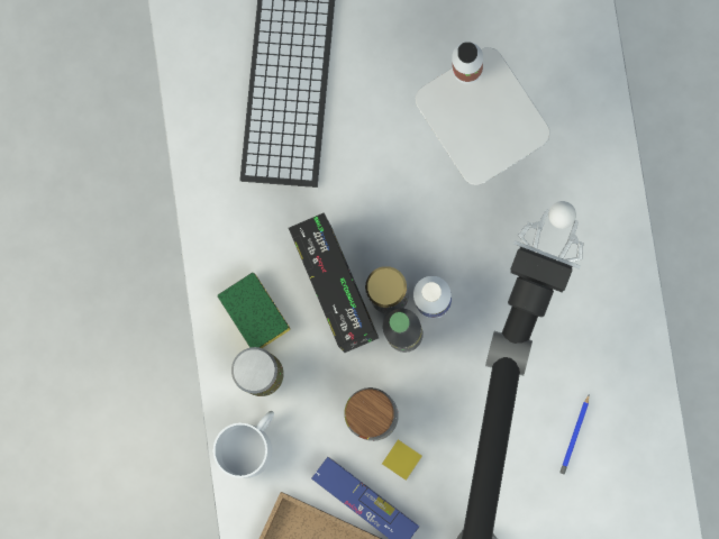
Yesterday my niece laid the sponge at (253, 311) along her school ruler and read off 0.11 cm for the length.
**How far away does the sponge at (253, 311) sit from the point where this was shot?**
roughly 3.07 m

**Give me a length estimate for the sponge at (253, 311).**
I think there's been a mix-up: it looks like 0.11 m, not 0.11 cm.

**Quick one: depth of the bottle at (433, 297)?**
roughly 2.95 m

